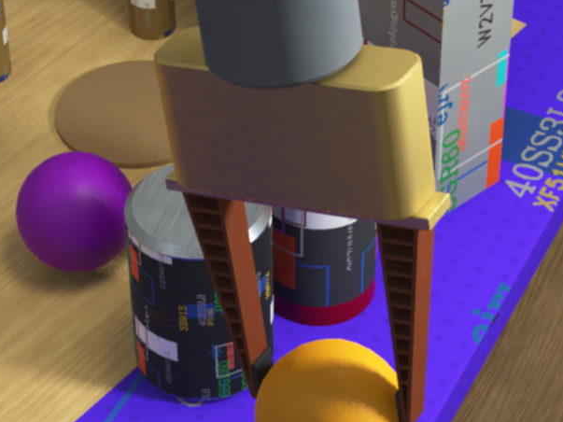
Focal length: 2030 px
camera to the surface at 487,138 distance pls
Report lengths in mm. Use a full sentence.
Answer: The z-distance from the camera to the surface at 487,138 is 1164 millimeters.
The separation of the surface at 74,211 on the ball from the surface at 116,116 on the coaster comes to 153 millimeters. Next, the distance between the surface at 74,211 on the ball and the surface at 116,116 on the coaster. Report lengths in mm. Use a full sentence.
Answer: The 3D distance between the surface at 74,211 on the ball and the surface at 116,116 on the coaster comes to 153 millimeters.
